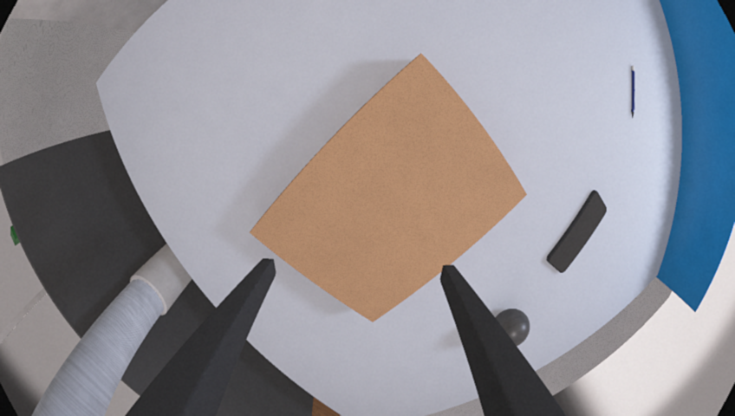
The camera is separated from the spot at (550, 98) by 0.235 meters.
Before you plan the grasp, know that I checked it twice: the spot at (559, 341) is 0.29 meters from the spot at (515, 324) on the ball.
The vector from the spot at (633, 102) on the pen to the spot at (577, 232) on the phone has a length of 0.231 meters.
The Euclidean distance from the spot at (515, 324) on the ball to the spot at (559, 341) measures 0.29 meters.
